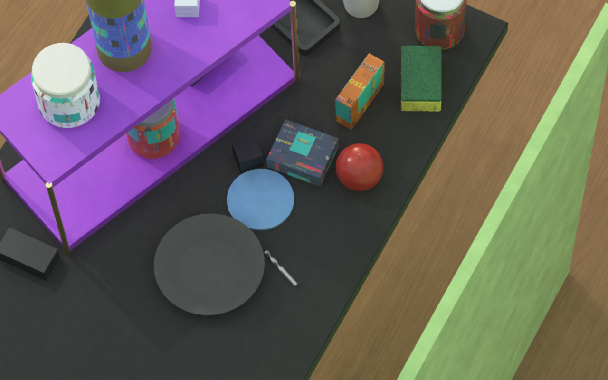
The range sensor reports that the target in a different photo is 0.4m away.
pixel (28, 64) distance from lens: 4.5m.
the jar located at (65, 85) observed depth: 3.2m.
